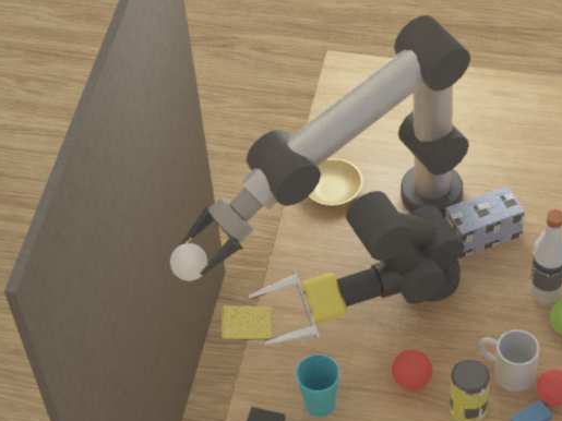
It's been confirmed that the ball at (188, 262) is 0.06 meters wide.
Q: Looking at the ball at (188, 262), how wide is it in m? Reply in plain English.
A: 0.06 meters wide.
